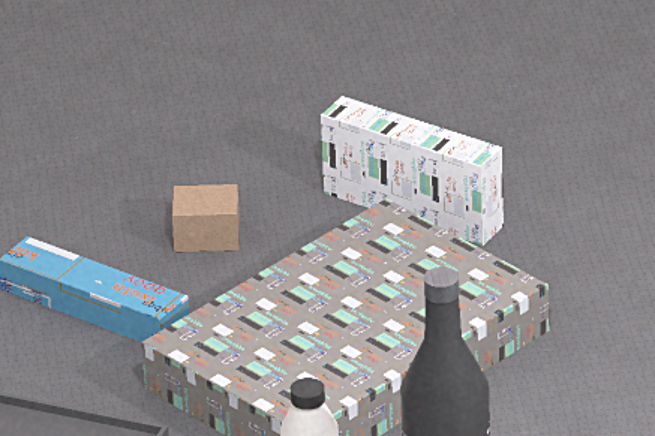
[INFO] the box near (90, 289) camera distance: 5.35 metres.
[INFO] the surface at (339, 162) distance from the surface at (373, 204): 0.05 metres.
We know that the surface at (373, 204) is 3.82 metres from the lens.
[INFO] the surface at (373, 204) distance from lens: 3.82 metres.
